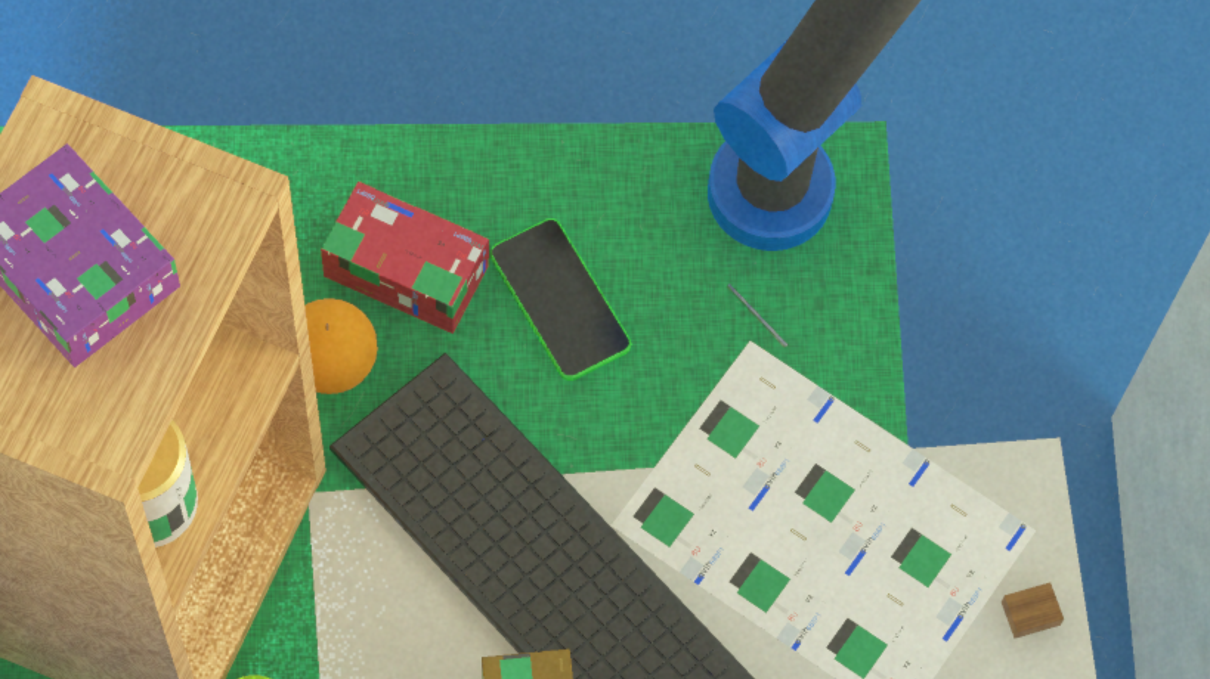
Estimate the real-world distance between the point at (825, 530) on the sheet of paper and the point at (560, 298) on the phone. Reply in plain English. A straight line from the point at (825, 530) on the sheet of paper to the point at (560, 298) on the phone would be 0.3 m long.
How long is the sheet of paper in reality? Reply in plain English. The longest visible dimension of the sheet of paper is 0.3 m.
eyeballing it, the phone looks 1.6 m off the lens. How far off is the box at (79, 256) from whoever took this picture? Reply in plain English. In camera coordinates, the box at (79, 256) has a depth of 2 m.
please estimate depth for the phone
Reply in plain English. The phone sits 2.7 m from the camera.
